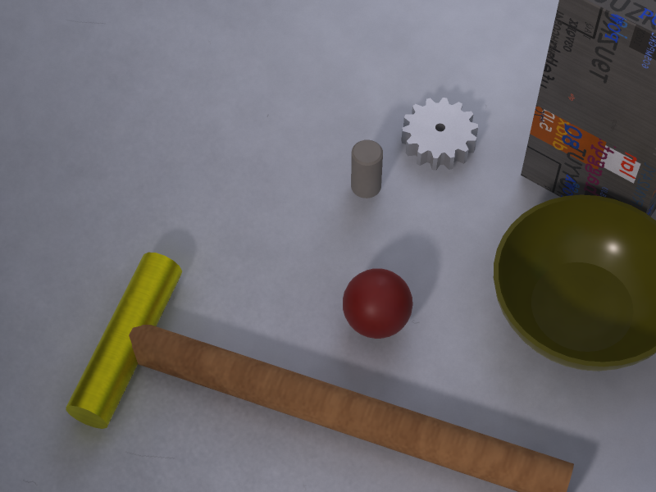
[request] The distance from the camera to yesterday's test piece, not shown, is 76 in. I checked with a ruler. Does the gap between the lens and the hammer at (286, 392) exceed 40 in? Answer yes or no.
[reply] no
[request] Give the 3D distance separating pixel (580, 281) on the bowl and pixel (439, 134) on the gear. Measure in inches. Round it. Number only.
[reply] 5
